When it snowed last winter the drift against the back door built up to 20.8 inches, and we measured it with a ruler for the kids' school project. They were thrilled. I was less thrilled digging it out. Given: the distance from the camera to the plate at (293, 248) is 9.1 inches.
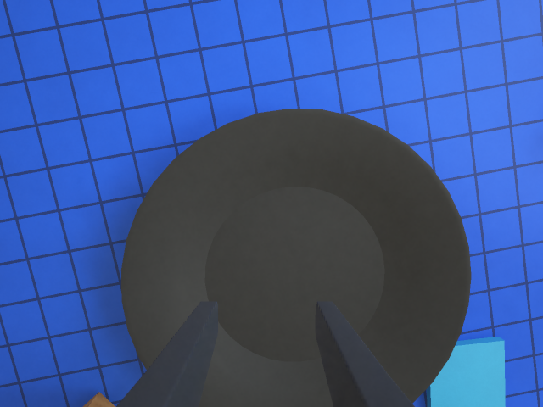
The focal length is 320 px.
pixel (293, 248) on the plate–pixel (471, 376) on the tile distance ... 6.8 inches
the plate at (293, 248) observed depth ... 9.1 inches
